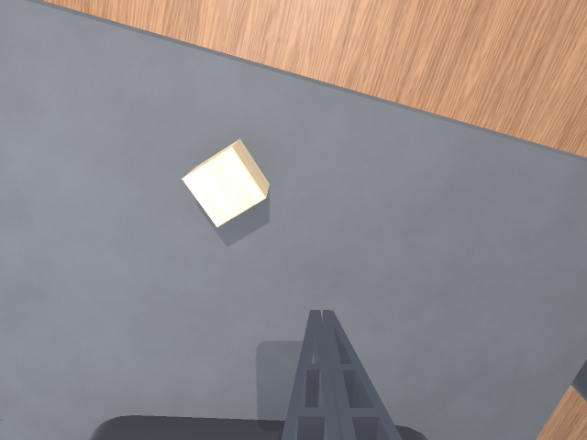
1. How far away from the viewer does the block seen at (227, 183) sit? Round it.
18 cm.
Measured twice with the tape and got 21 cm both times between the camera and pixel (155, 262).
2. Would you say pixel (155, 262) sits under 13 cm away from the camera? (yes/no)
No.
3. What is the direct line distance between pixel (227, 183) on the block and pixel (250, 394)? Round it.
14 cm.
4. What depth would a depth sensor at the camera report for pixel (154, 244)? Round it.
21 cm.
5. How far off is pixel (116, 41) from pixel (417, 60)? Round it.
96 cm.
